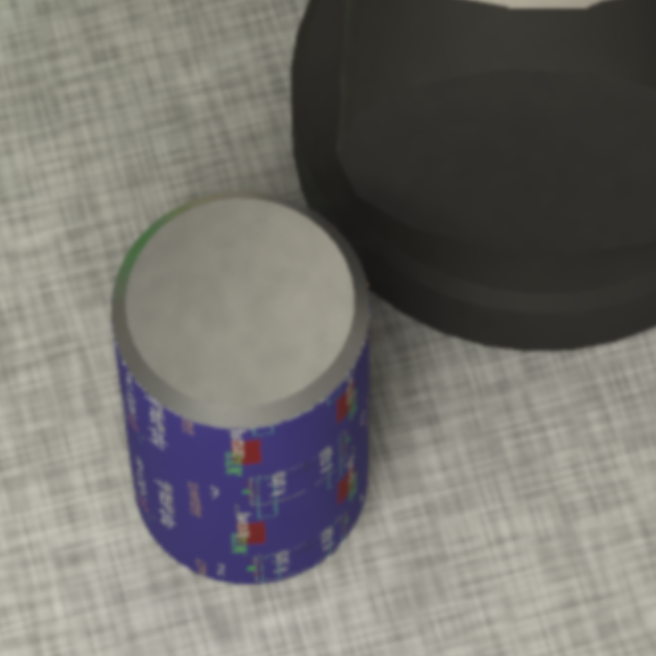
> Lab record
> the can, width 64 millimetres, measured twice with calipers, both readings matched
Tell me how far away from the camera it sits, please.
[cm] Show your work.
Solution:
Physical size = 6.4 cm, as given
Edge pixels: (121, 389), (367, 389)
Size in pixels = 367 - 121 = 246 px
Focal length ≈ 4130 px
Distance = focal length * physical size / size in pixels = 4130 * 6.4 / 246 = 107.4 cm
